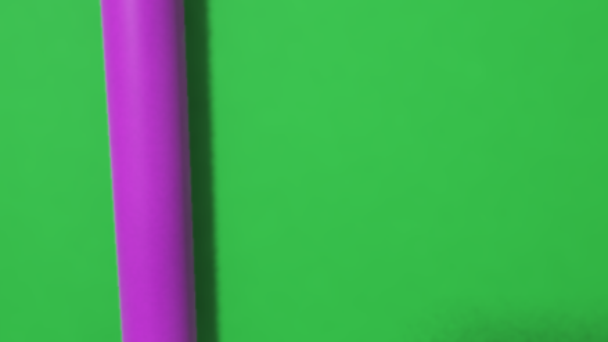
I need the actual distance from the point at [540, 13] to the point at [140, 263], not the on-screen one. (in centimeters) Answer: 8.1 centimeters
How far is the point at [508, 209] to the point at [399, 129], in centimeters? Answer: 2.6 centimeters
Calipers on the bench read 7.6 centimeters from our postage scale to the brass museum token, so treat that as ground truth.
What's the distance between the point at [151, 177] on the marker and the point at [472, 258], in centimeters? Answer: 6.1 centimeters
